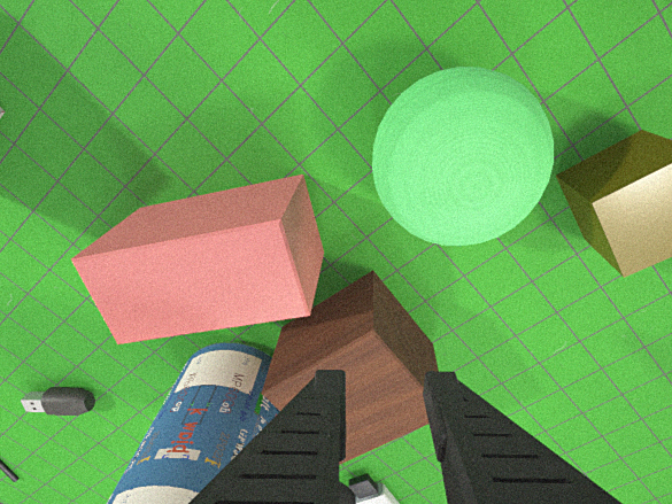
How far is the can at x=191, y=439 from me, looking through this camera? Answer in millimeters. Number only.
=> 150
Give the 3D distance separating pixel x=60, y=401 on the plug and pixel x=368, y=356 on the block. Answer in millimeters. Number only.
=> 166
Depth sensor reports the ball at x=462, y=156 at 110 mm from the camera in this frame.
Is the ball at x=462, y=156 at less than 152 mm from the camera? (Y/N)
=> Y
